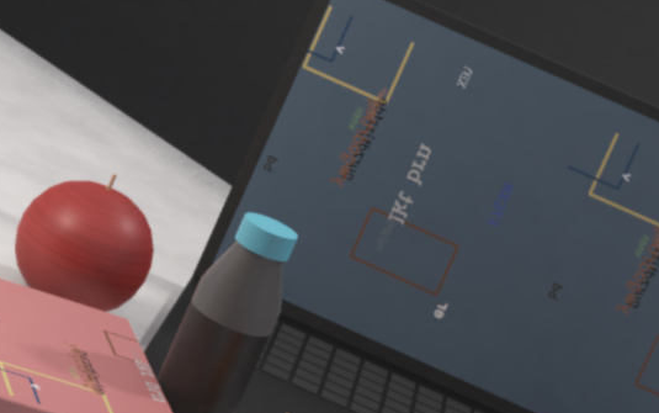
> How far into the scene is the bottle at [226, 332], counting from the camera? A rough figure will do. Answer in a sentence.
The z-distance from the camera to the bottle at [226, 332] is 4 ft.
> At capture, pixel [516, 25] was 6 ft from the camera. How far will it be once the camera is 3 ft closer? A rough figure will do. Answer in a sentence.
That would be 3 ft.
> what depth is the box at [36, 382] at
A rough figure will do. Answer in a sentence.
The box at [36, 382] sits 4 ft from the camera.
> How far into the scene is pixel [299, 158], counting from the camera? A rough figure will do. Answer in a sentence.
The z-distance from the camera to pixel [299, 158] is 5 ft.
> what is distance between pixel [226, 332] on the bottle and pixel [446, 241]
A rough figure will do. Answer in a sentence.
The Euclidean distance from pixel [226, 332] on the bottle to pixel [446, 241] measures 1 ft.
